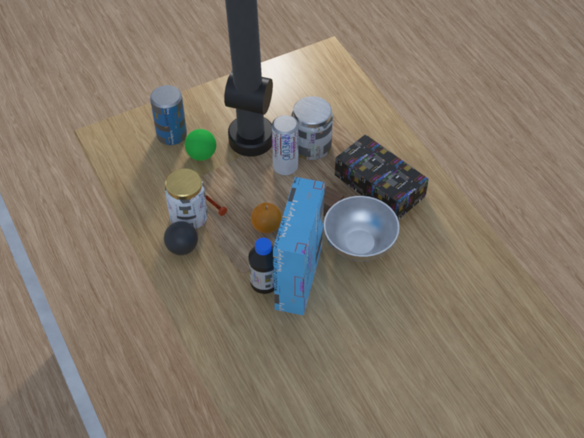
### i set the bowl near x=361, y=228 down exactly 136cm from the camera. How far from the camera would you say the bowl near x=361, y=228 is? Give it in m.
1.36

